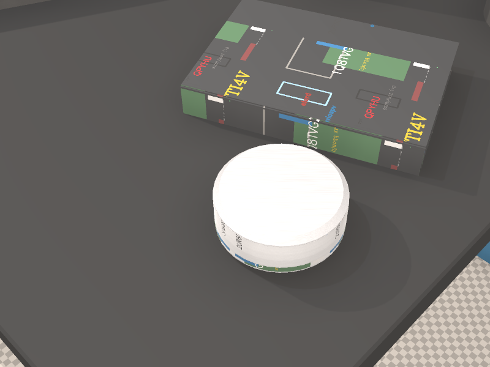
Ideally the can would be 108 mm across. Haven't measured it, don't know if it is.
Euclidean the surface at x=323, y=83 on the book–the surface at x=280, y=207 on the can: 130 mm
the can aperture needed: 81 mm
